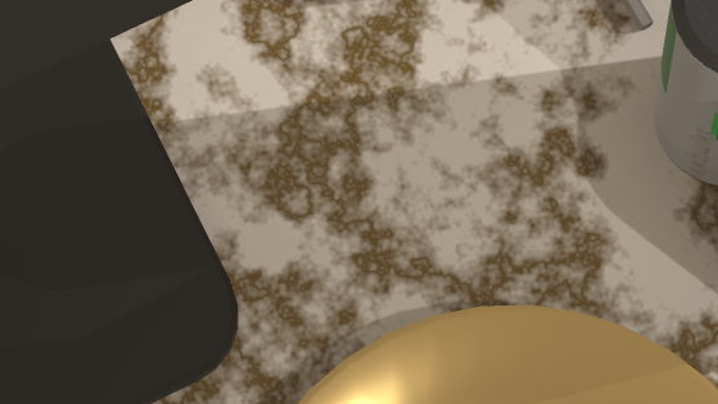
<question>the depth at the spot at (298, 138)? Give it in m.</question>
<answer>1.44 m</answer>
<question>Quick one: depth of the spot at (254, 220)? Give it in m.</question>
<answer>1.44 m</answer>
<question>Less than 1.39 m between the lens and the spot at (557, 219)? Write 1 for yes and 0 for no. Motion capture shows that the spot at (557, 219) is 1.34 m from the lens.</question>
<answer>1</answer>
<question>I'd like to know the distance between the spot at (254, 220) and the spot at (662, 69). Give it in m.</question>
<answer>0.15 m</answer>
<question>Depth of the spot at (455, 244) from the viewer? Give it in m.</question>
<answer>1.34 m</answer>
